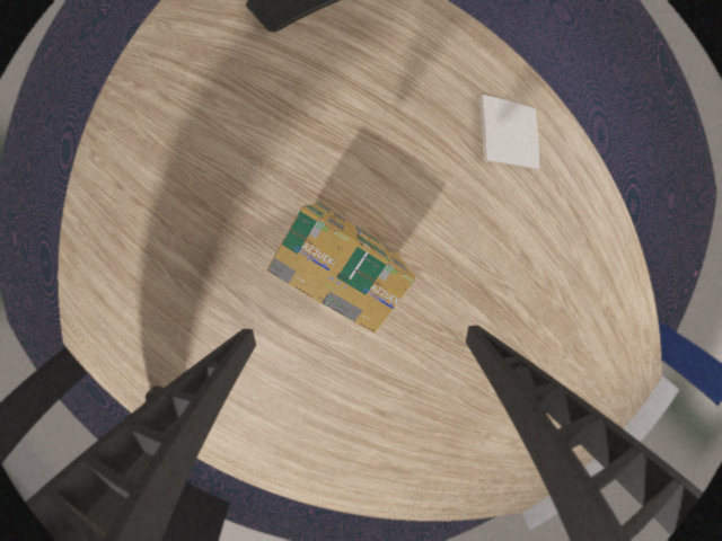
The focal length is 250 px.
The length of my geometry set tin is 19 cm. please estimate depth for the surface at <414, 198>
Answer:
Maybe 23.5 cm.
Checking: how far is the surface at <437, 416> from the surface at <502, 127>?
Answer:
38.5 cm
